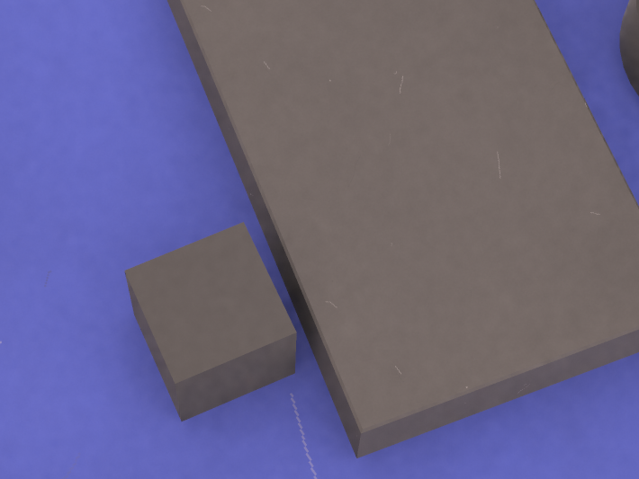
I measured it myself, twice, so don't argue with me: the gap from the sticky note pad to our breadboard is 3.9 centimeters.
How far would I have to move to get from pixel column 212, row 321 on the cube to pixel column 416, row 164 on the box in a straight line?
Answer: approximately 8 centimeters
